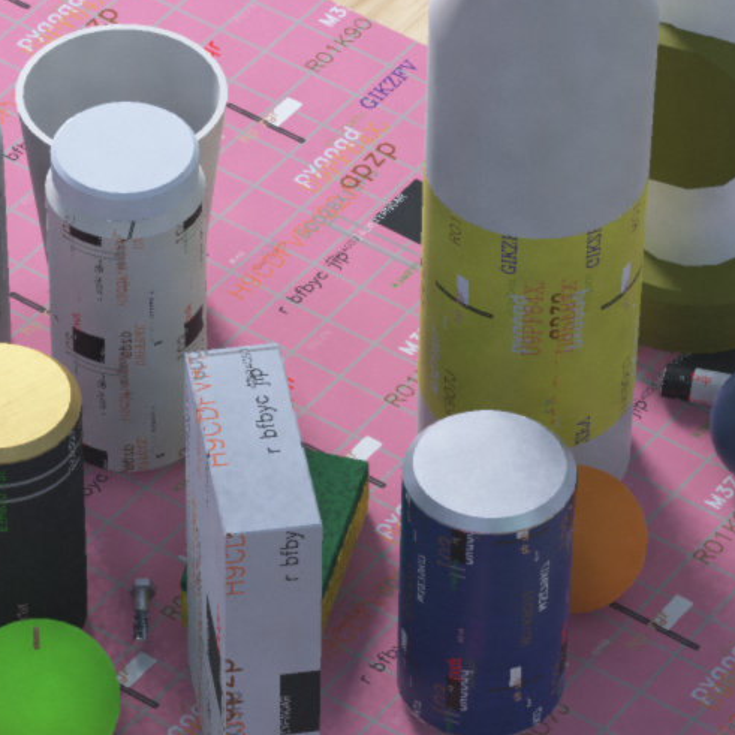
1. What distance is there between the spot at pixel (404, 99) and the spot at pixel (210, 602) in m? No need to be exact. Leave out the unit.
0.4
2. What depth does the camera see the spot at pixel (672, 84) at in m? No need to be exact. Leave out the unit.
2.2
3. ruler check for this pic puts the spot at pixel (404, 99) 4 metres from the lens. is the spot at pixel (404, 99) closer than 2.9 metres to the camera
no
